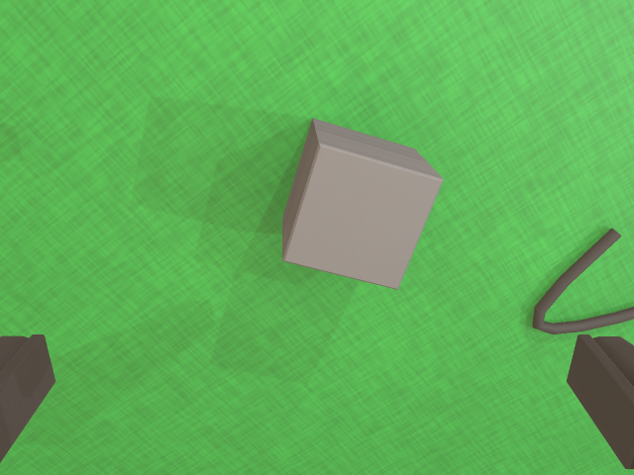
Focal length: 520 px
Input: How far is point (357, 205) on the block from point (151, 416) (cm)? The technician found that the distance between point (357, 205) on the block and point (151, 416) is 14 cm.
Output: 14 centimetres
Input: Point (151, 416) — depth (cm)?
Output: 22.4 centimetres
